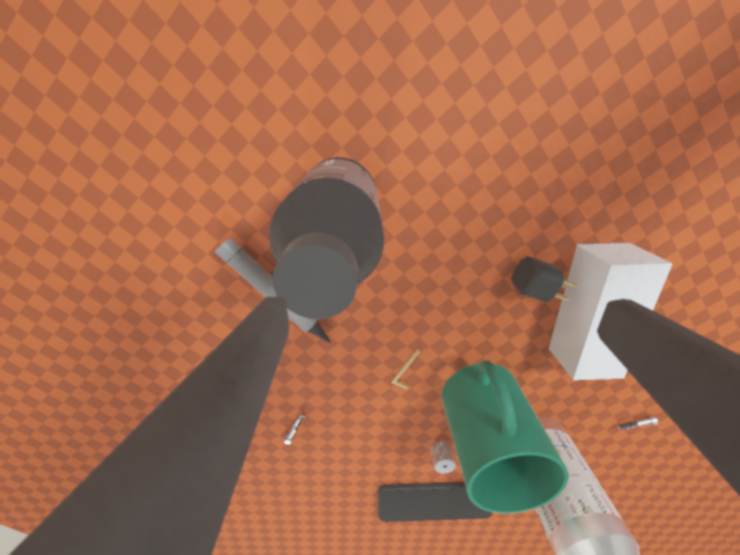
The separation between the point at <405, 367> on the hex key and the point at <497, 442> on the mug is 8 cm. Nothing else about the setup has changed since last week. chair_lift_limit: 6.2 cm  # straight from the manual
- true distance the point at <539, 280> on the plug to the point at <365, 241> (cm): 13
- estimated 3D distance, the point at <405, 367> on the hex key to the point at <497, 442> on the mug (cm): 8
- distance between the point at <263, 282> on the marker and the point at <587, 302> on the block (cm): 20
